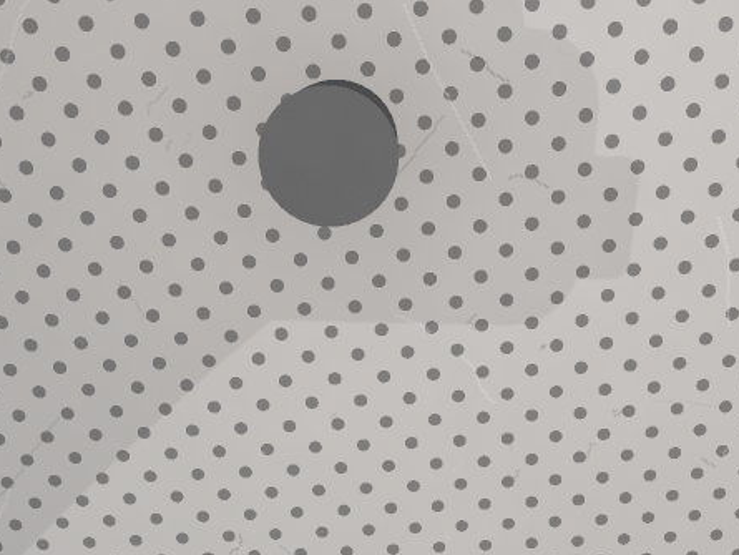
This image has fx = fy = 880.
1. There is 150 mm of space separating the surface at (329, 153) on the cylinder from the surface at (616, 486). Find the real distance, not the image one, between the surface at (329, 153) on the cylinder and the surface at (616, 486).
150 mm
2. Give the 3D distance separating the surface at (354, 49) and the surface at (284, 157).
49 mm
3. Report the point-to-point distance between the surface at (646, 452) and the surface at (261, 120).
162 mm
